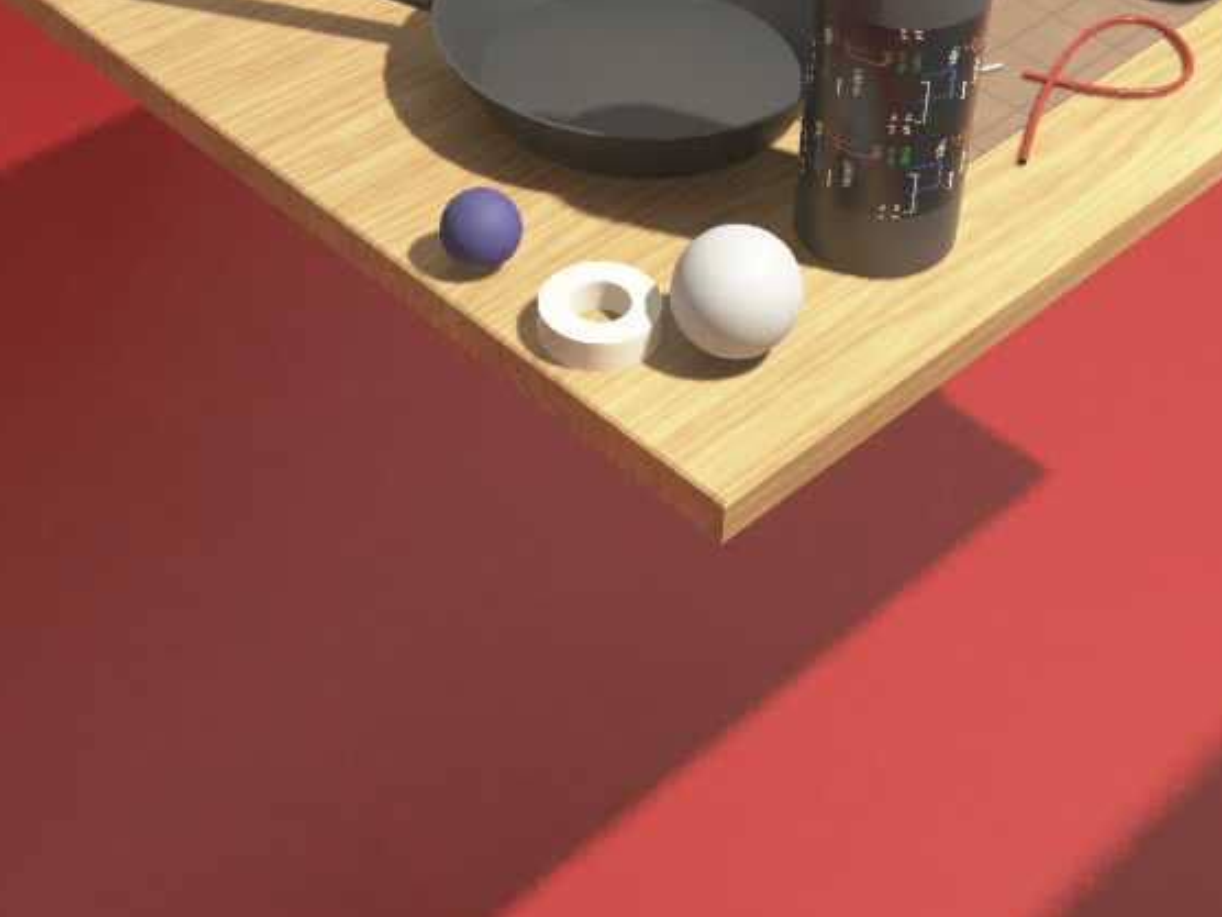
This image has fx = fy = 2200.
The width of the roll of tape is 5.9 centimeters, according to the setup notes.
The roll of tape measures 5.9 centimeters across.
